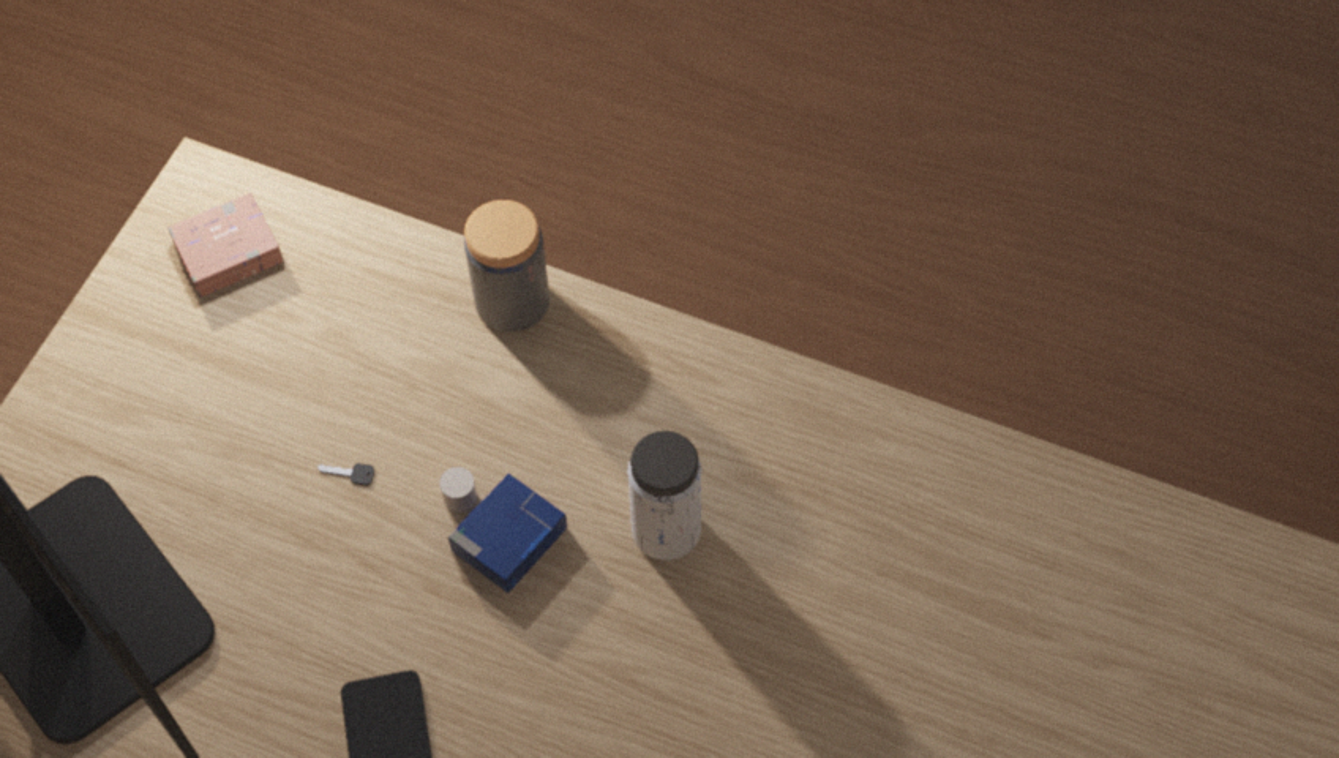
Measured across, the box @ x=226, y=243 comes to 0.09 m.
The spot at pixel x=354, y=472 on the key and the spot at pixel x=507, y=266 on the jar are 0.24 m apart.
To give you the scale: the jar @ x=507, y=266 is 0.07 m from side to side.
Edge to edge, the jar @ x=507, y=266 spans 0.07 m.
